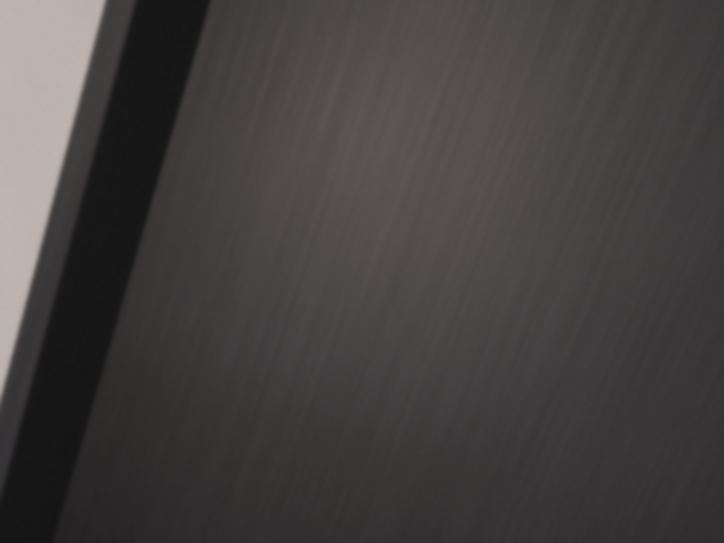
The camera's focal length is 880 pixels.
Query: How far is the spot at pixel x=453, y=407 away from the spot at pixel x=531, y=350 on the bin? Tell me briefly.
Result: About 1.8 cm apart.
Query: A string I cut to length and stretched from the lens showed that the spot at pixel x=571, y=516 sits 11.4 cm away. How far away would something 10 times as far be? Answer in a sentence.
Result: That would be 114 cm.
